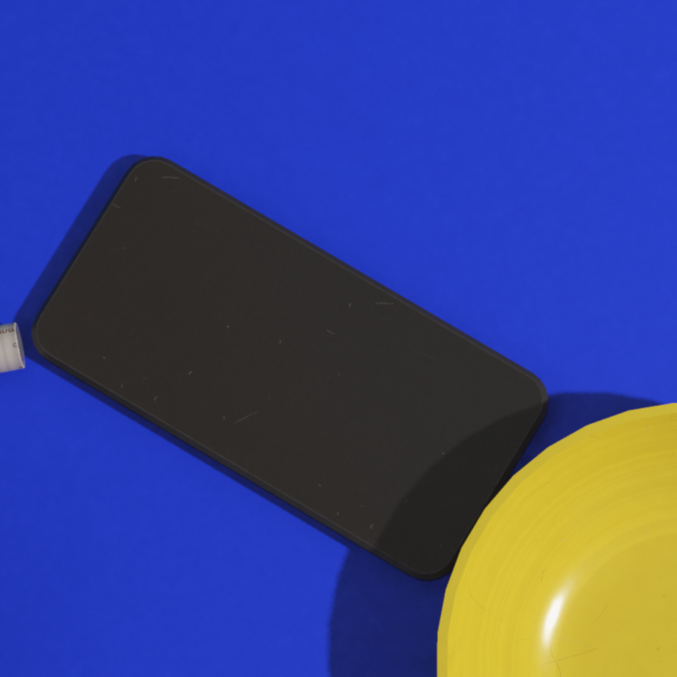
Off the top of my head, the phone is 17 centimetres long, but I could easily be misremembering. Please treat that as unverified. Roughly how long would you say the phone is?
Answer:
15 centimetres
